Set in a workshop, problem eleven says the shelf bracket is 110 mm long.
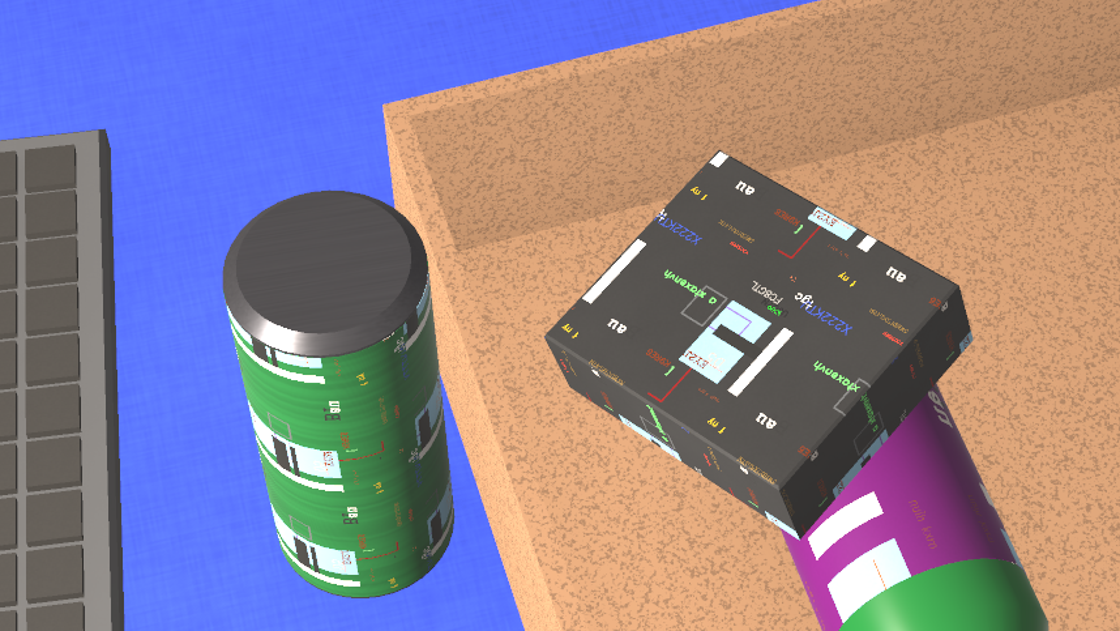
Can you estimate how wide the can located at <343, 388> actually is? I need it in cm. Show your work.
Depth ~ 65.7 cm
Edges: (248, 404), (440, 384)
Size in the image = sqrt((440 - 248)**2 + (404 - 384)**2) = 193 px
Focal length ~ 2450 px
Actual size = depth * size in the image / focal length = 65.7 * 193 / 2450 = 5.2 cm
